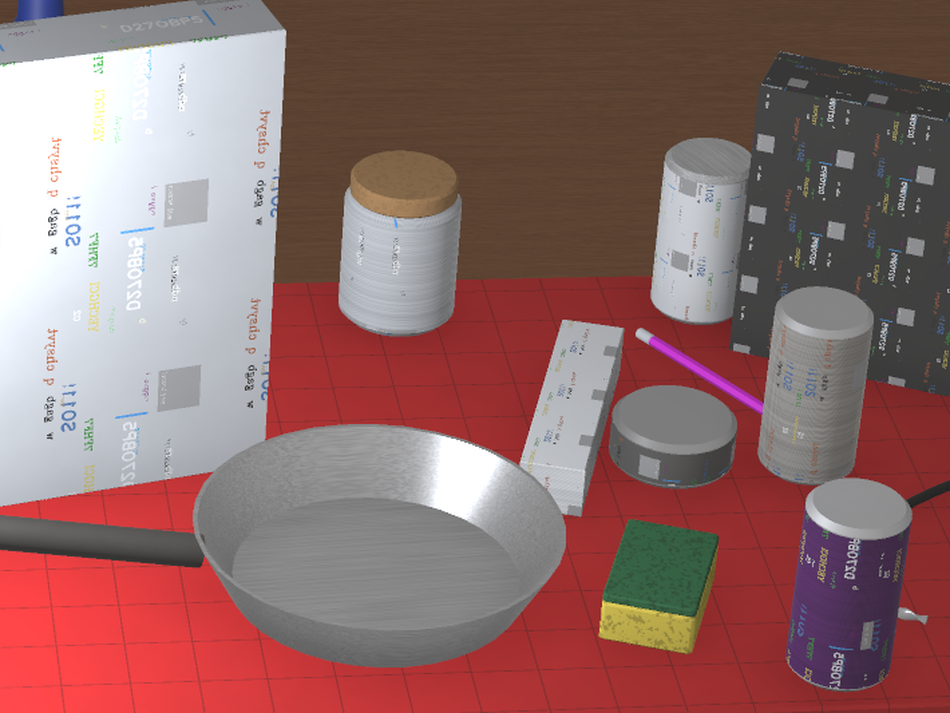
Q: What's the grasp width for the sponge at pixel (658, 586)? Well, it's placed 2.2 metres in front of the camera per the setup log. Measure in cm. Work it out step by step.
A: Depth ≈ 220.0 cm (as stated)
Opposite edges: (609, 577), (707, 595)
Size in the image = sqrt((707 - 609)^2 + (595 - 577)^2) = 100 px
Focal length ≈ 4150 px
Physical size = depth * size in the image / focal length = 220.0 * 100 / 4150 = 5.3 cm
